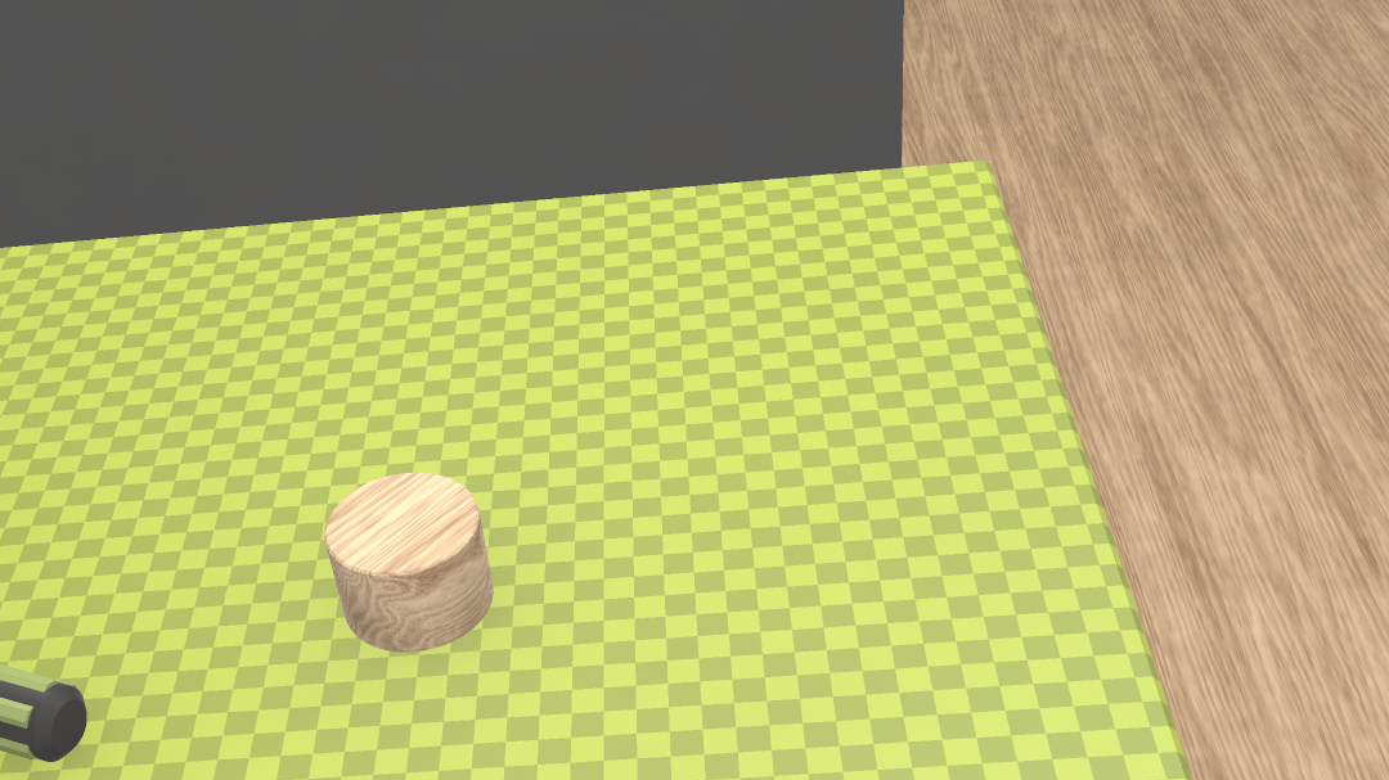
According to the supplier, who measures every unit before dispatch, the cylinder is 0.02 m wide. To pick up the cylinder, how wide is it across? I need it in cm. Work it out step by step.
Actual span: about 2.0 cm (as stated)
Answer: 2.0 cm
